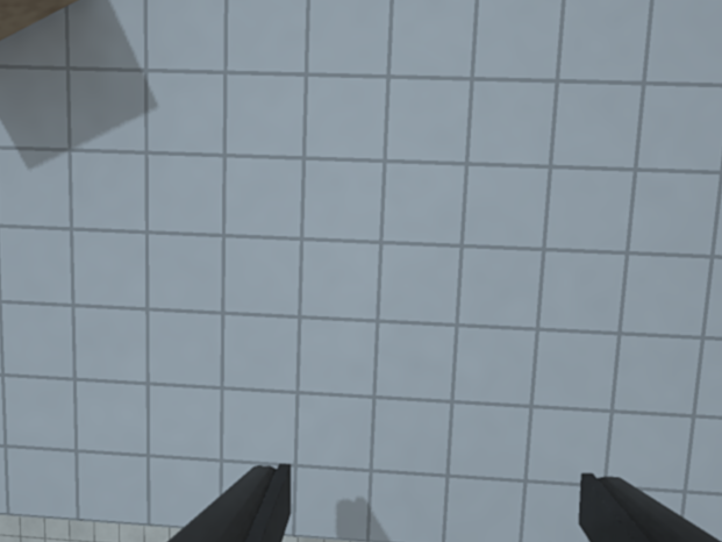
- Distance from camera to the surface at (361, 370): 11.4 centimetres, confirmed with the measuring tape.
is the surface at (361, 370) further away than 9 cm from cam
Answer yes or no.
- Yes.
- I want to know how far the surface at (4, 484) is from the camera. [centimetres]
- Roughly 12.2 cm.
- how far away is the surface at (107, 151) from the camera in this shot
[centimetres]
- Roughly 11.2 cm.
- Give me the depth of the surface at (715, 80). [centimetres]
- Roughly 10.3 cm.
